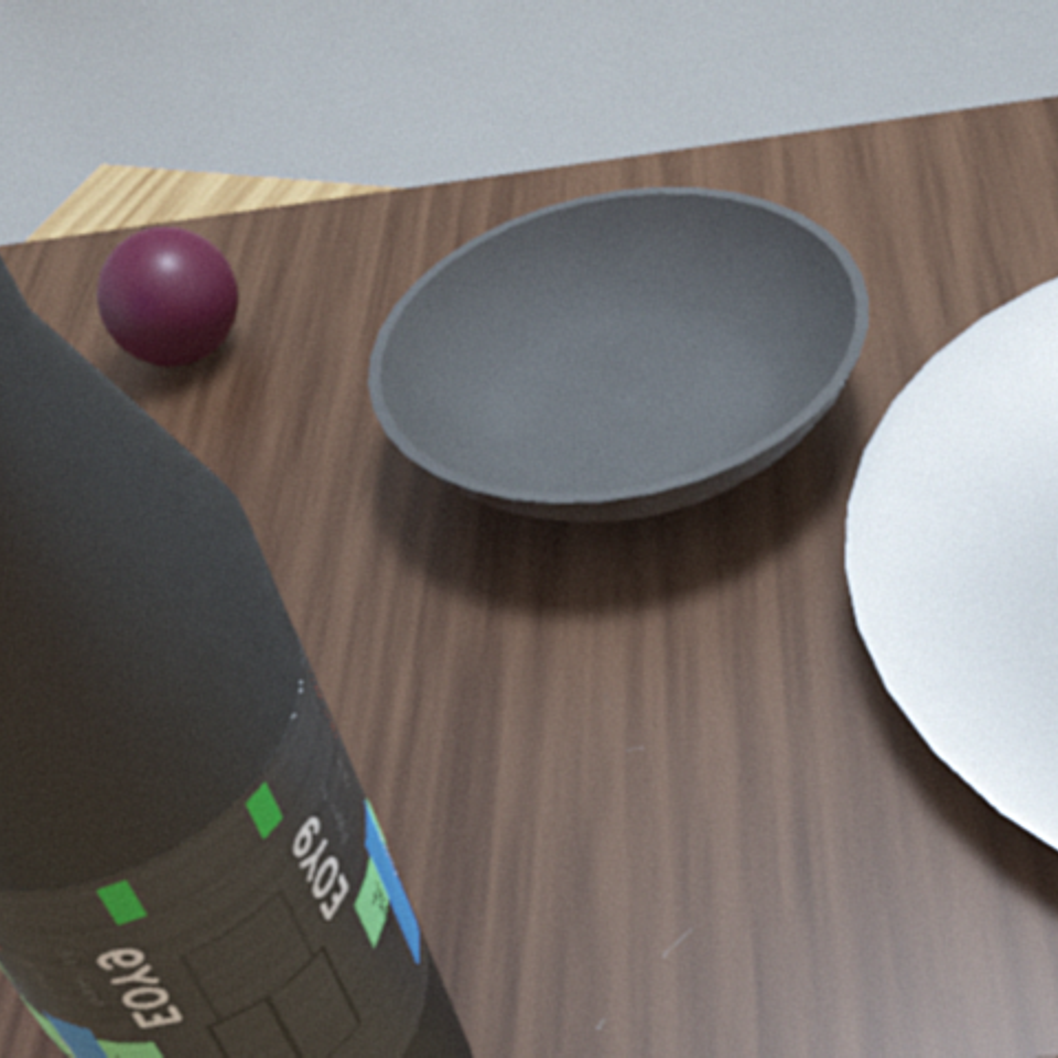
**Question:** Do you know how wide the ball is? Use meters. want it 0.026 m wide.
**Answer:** About 0.038 m.

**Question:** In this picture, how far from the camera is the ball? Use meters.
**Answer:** About 0.479 m.

